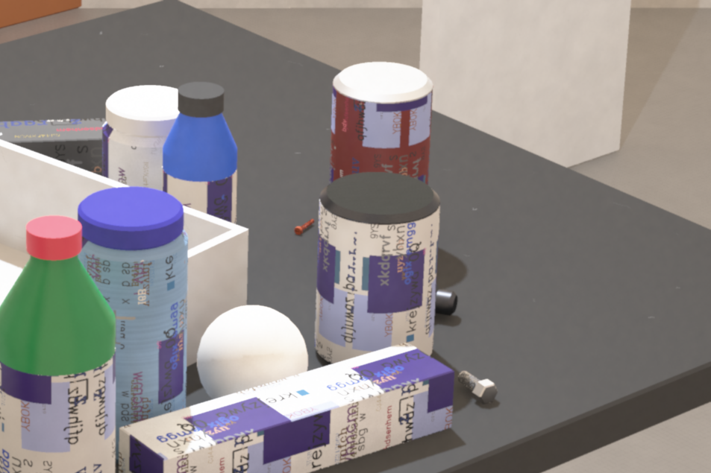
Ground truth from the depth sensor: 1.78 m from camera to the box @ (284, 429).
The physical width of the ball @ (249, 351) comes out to 0.06 m.
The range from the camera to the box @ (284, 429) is 1.78 m.
